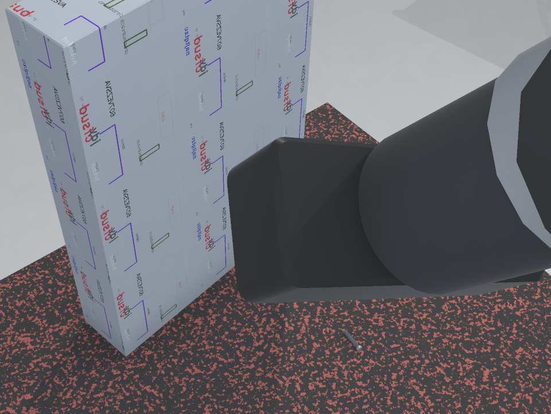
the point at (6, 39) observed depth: 210.2cm
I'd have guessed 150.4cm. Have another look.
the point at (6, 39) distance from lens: 210.2cm
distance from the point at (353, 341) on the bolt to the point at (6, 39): 172.9cm
